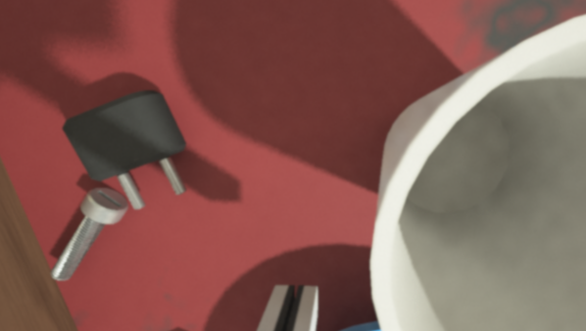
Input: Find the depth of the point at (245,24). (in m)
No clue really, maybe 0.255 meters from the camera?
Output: 0.133 meters.
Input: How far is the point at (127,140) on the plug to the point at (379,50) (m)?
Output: 0.097 meters.
